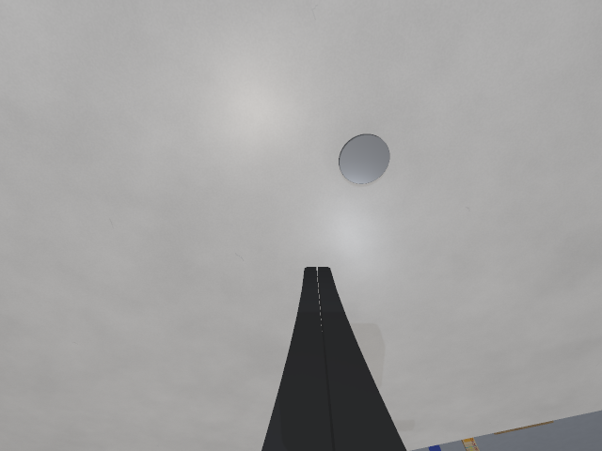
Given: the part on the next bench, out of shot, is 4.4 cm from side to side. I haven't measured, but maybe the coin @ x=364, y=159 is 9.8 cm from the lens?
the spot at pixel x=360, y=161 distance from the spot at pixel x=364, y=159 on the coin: 0.2 cm
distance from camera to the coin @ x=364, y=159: 12.8 cm
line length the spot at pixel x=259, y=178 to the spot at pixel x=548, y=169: 13.8 cm
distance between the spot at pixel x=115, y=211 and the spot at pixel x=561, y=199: 22.3 cm
